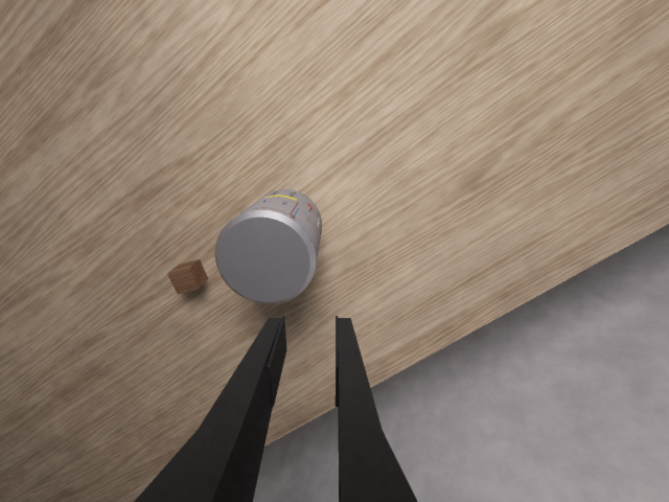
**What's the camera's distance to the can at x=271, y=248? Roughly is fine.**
0.21 meters

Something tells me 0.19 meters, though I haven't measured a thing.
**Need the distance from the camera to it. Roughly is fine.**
0.21 meters

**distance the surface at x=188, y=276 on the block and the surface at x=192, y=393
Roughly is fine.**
0.19 meters

